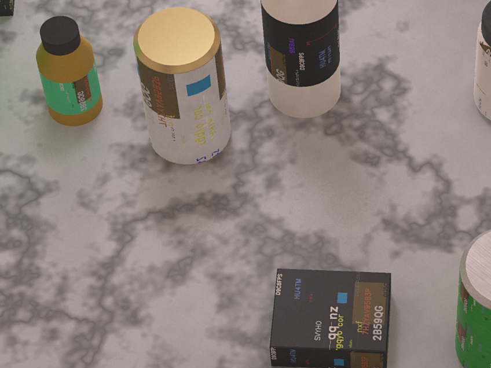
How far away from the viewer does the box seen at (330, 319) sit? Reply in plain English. The camera sees the box seen at (330, 319) at a depth of 1.34 meters.
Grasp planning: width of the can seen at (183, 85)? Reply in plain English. The can seen at (183, 85) has a width of 0.06 meters.
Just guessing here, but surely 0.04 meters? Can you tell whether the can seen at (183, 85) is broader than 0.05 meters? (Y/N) Y
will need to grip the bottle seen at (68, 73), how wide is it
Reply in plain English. The width of the bottle seen at (68, 73) is 0.04 meters.
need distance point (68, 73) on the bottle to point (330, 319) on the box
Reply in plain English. The segment joining point (68, 73) on the bottle and point (330, 319) on the box has a length of 0.3 meters.
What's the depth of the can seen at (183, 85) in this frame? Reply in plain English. The depth of the can seen at (183, 85) is 1.37 meters.
